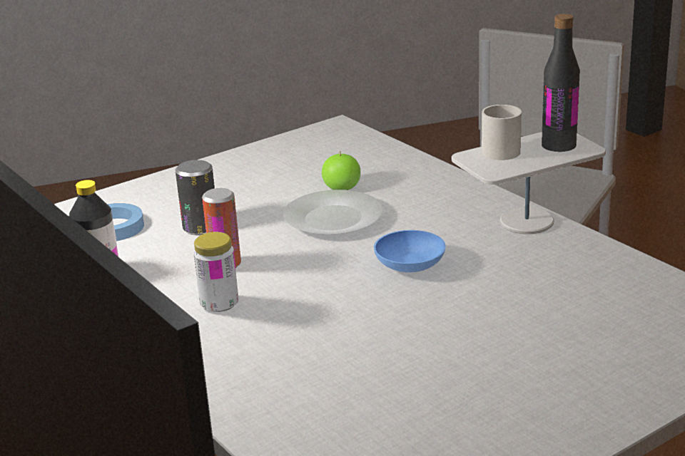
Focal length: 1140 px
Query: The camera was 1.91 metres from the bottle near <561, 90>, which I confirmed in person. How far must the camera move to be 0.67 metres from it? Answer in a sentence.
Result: That comes to 1.24 metres.
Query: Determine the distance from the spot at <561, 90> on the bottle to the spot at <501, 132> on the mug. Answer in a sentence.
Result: It comes to 0.12 metres.
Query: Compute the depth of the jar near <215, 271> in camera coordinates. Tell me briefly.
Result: Depth: 1.76 metres.
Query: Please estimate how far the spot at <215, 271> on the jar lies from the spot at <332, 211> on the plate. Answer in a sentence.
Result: I get 0.39 metres.
